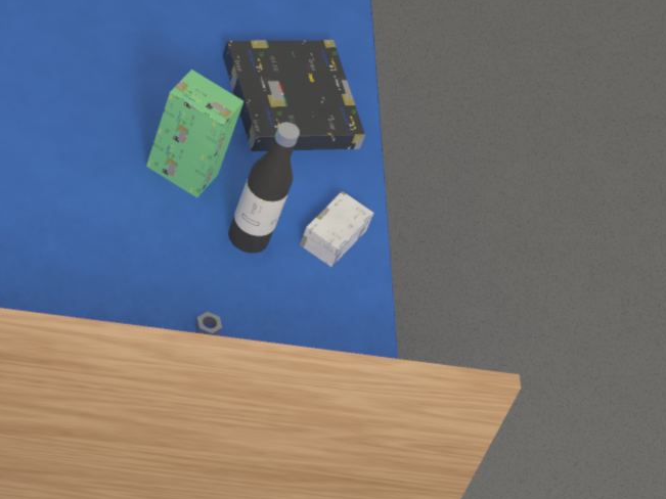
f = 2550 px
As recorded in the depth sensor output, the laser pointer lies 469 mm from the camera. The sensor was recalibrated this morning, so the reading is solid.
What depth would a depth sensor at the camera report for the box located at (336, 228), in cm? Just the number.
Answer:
363
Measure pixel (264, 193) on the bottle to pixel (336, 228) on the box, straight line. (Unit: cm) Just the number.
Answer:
16
